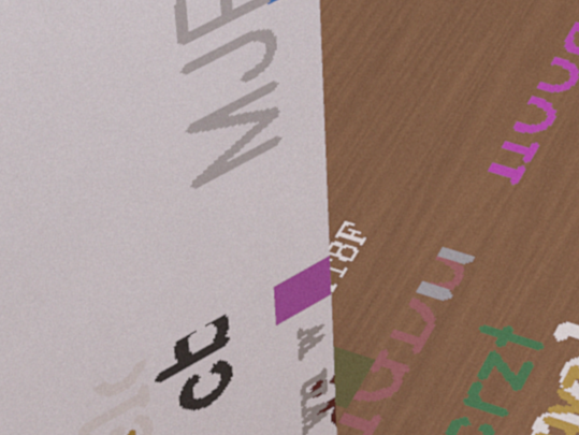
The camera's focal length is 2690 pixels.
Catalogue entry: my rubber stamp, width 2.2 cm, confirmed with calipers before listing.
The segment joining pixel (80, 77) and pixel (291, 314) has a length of 7.1 cm.
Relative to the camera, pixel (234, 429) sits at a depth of 40.6 cm.
